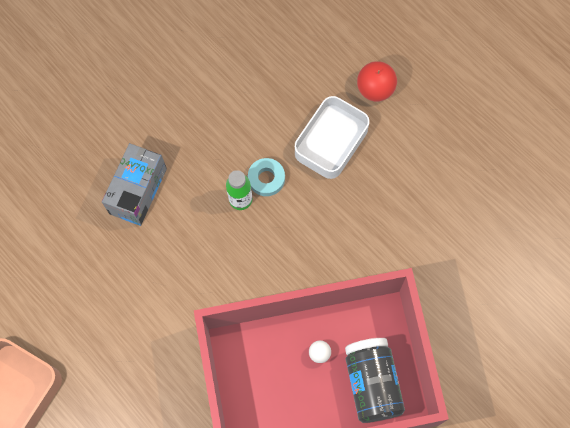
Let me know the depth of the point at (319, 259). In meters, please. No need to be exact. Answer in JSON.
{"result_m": 1.7}
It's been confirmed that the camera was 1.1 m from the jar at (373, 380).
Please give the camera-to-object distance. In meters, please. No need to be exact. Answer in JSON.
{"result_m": 1.1}
